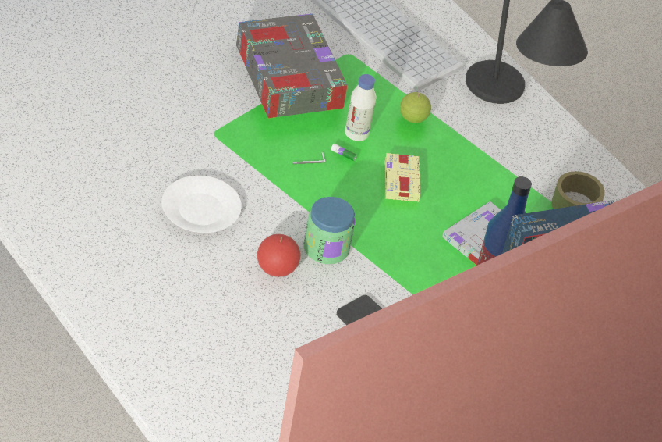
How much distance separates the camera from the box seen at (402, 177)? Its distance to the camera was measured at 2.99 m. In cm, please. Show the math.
Distance from the camera ≈ 299.0 cm (from the question)
So the depth is 299.0 cm.
